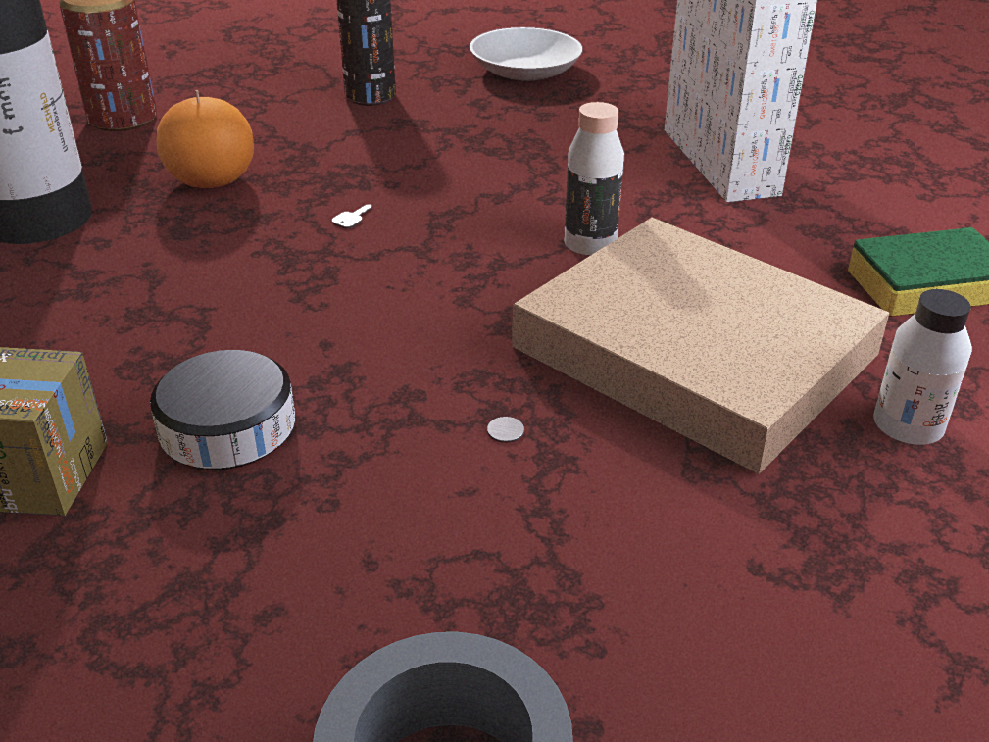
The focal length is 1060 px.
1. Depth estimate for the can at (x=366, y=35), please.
Approximately 1053 mm
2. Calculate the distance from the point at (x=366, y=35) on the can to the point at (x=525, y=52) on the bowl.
Approximately 228 mm
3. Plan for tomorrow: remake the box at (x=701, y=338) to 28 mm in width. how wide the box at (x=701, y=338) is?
Approximately 208 mm
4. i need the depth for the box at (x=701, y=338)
Approximately 712 mm
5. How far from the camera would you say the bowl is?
Approximately 1216 mm
